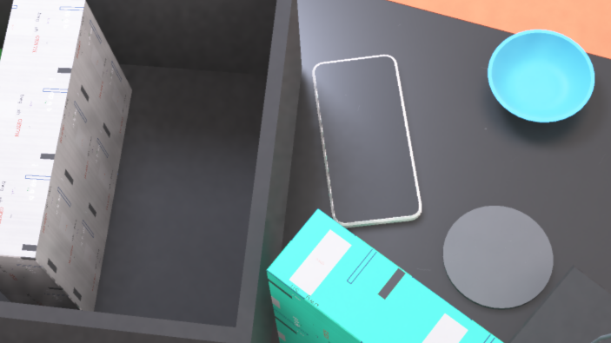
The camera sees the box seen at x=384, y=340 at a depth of 83.8 cm.
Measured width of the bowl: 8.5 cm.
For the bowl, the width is 8.5 cm.
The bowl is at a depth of 110.2 cm.
